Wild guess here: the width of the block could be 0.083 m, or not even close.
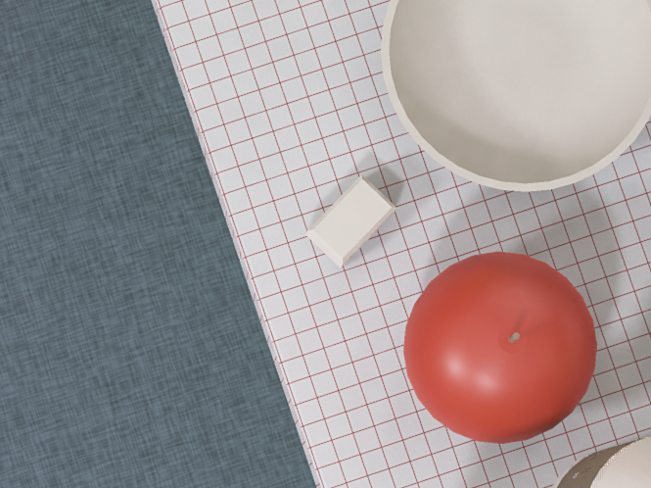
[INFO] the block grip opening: 0.018 m
